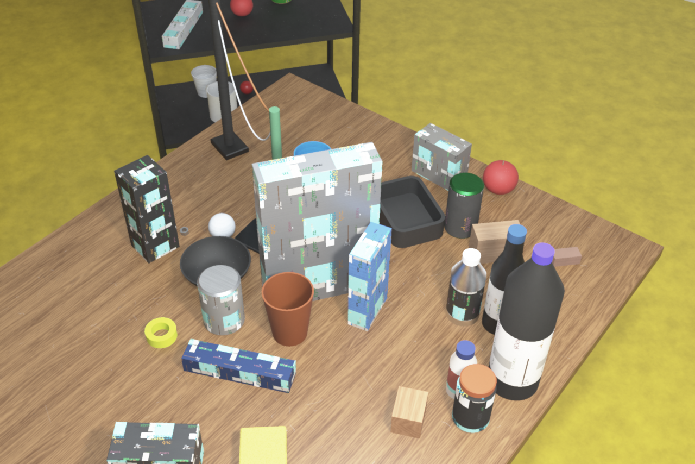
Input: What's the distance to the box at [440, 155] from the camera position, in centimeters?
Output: It's about 176 centimetres away.
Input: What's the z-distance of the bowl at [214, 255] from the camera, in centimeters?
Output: Approximately 165 centimetres.
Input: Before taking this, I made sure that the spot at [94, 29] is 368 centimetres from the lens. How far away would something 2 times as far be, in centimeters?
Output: It works out to 736 centimetres.
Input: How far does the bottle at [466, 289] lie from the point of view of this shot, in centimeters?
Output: 148 centimetres.
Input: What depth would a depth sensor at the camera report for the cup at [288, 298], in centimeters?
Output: 151 centimetres from the camera.
